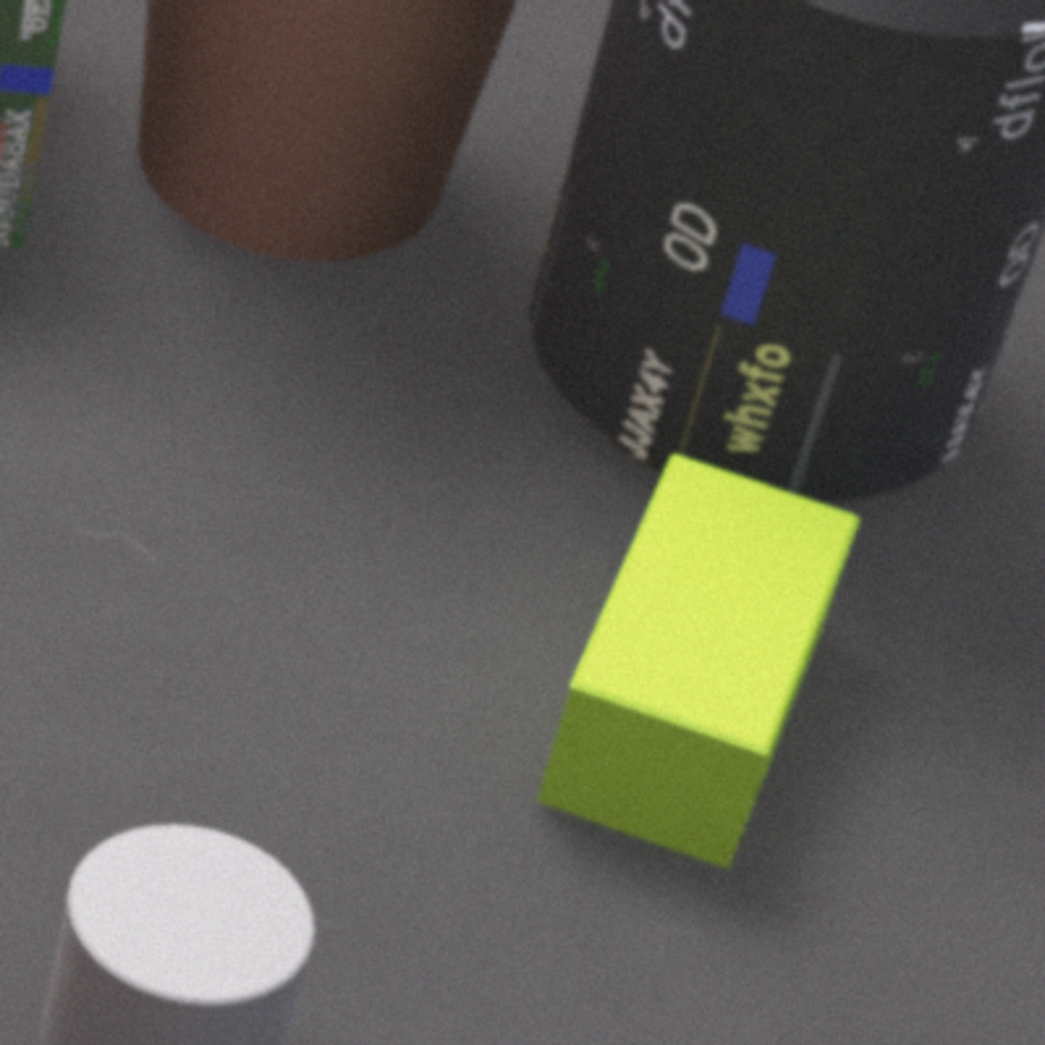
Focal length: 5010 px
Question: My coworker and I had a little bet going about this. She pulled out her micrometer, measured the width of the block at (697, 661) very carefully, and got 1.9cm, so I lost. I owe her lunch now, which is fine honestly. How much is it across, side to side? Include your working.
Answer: True span ≈ 1.9 cm (your figure)
No estimate is needed, so the answer is 1.9 cm.
